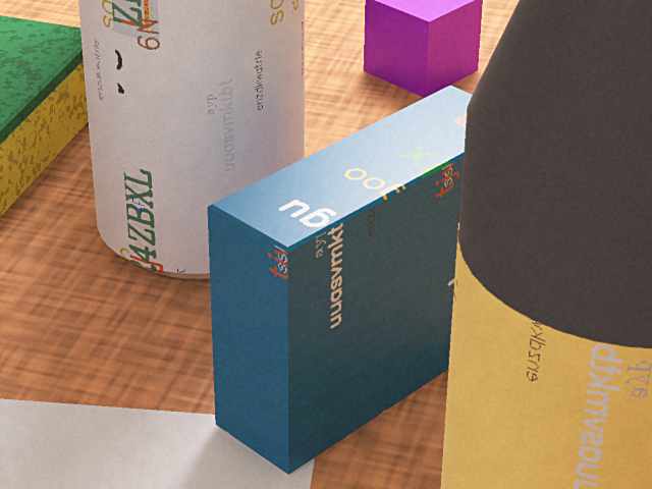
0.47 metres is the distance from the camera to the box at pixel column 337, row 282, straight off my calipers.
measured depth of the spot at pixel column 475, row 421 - 0.346 metres
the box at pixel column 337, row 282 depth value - 0.47 metres
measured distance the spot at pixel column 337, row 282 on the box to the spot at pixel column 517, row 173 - 0.169 metres
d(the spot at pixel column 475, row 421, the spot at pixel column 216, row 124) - 0.222 metres
